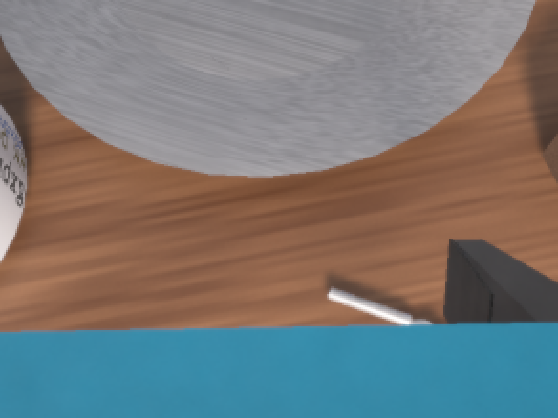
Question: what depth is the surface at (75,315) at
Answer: About 0.201 m.

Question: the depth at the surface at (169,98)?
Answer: About 0.21 m.

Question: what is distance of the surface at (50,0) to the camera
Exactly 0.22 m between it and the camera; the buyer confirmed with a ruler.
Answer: 0.22 m.

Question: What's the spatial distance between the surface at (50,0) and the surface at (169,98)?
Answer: About 0.05 m.

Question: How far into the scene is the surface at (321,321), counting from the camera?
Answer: About 0.2 m.

